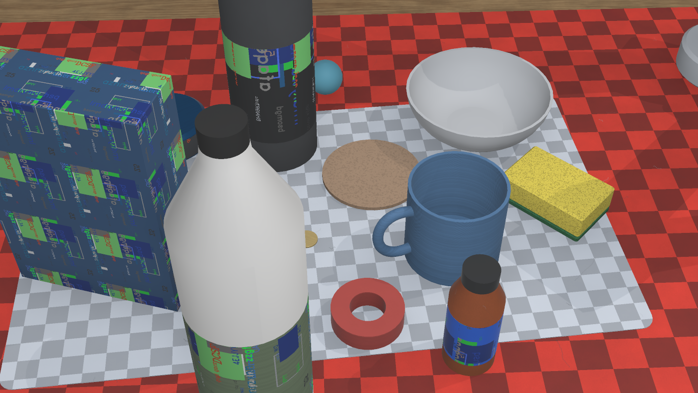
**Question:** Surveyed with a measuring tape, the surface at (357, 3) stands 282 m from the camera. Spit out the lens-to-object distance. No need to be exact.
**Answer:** It looks closer to 282 cm, so I'd double-check that 282 m.

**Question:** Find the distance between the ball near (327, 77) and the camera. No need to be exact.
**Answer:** 99 cm

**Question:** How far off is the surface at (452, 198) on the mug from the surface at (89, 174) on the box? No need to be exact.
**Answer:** 35 cm

